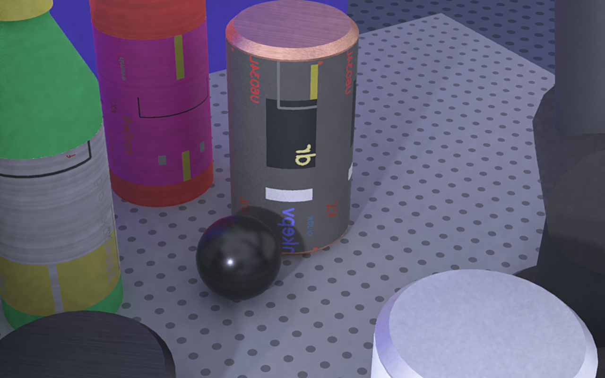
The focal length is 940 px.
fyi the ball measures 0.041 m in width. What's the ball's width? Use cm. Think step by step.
Real size = 4.1 cm (given)
No estimate is needed, so the answer is 4.1 cm.
